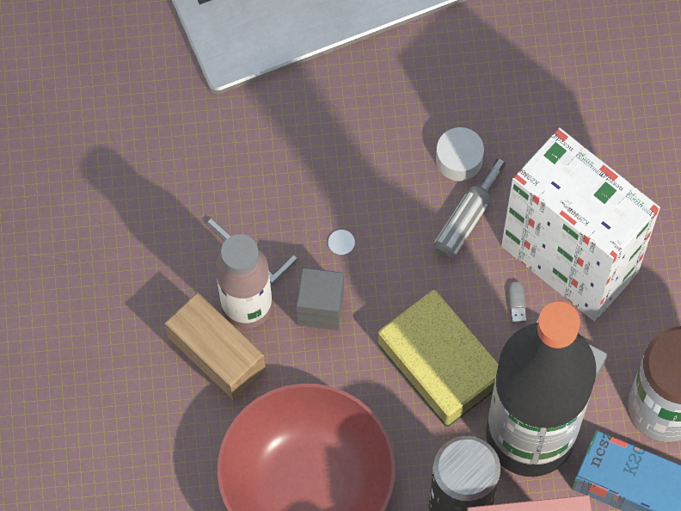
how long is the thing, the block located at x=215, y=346 That's around 9 cm.
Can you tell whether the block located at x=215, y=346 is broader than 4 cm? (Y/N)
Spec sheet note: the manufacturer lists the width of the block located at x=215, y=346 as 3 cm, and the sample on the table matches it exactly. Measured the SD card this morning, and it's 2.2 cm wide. N
